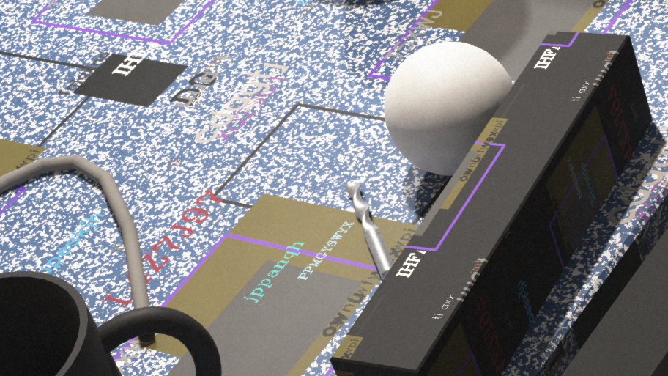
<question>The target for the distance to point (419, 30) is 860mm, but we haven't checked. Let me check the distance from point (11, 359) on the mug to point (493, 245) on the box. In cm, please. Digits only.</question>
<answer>19.3</answer>
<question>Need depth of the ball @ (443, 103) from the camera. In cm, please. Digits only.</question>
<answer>87.7</answer>
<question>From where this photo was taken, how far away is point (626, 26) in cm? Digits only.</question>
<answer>96.3</answer>
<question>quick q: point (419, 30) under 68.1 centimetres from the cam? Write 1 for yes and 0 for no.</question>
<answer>0</answer>
